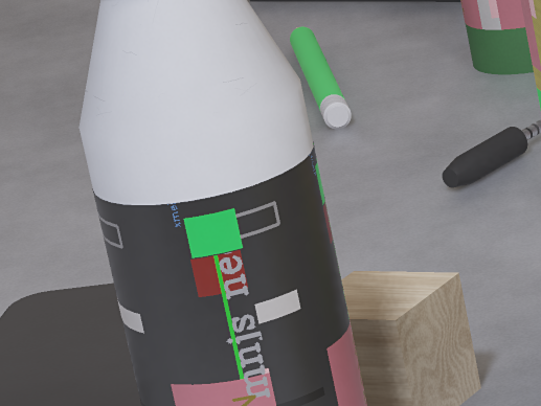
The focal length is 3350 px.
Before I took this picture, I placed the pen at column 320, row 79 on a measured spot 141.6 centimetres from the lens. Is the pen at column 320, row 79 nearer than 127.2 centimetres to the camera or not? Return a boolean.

false

